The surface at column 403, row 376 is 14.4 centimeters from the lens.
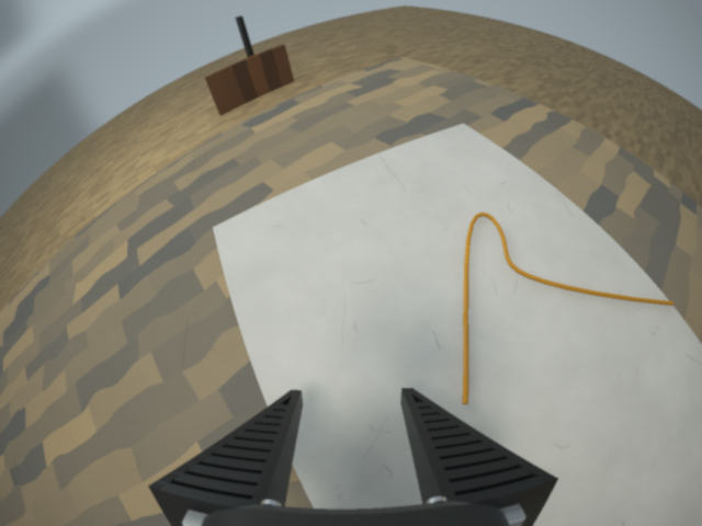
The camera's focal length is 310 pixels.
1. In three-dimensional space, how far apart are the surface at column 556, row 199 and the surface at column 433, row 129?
I get 13.4 centimeters.
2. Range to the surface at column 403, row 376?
No need to estimate: it's 14.4 centimeters.
